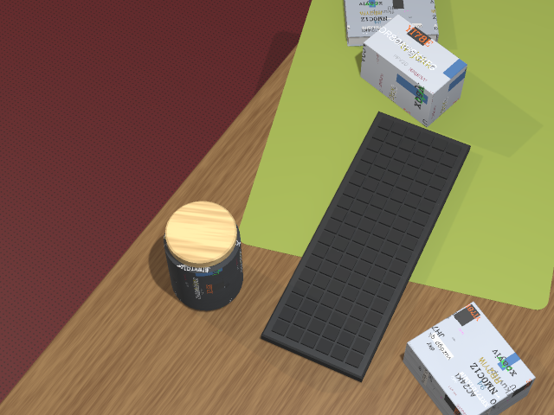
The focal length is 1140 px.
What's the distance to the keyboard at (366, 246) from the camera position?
approx. 4.6 feet
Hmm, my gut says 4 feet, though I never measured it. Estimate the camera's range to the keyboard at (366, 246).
approx. 4.6 feet
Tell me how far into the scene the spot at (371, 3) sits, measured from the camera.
approx. 5.2 feet
